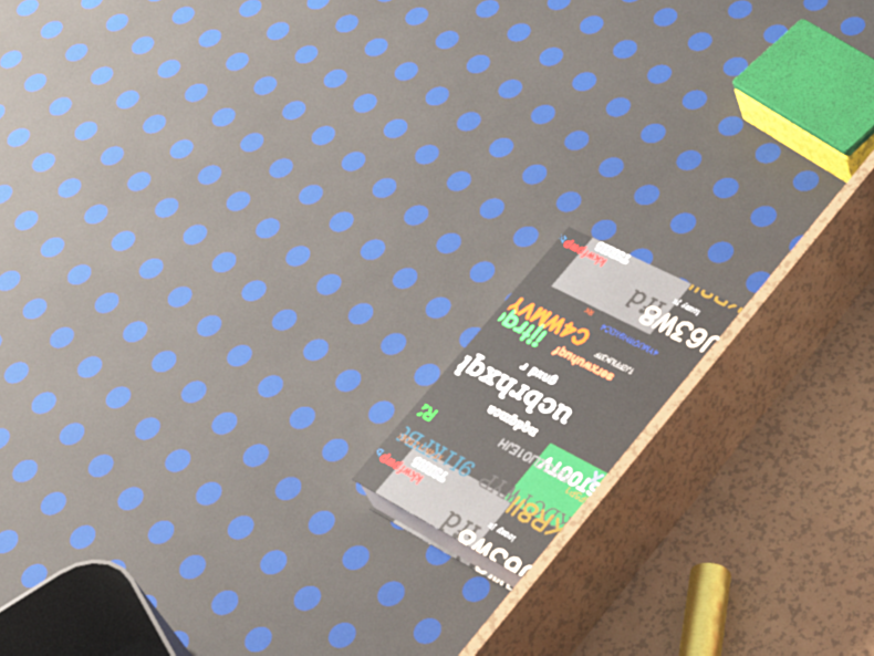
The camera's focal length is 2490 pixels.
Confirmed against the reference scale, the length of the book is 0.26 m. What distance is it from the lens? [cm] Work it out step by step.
Actual size = 26.0 cm (given)
Opposite edges: (426, 541), (652, 266)
Size in the image = √((652 - 426)² + (541 - 266)²) = 356 px
Depth = focal length × actual size / size in the image = 2490 × 26.0 / 356 = 181.9 cm
